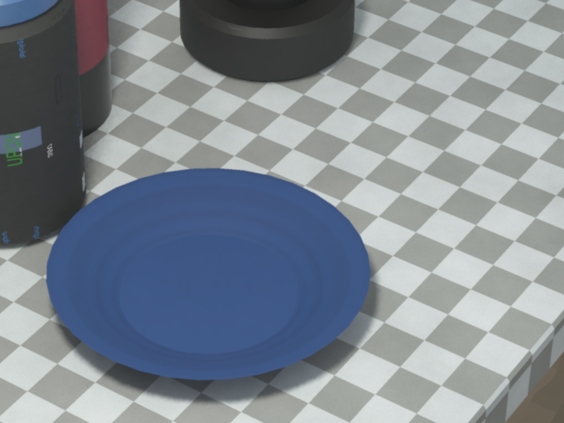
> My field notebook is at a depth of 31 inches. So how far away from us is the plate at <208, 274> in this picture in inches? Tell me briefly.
Roughly 39 inches.
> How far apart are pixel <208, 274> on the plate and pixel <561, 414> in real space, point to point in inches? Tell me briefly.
Roughly 52 inches.
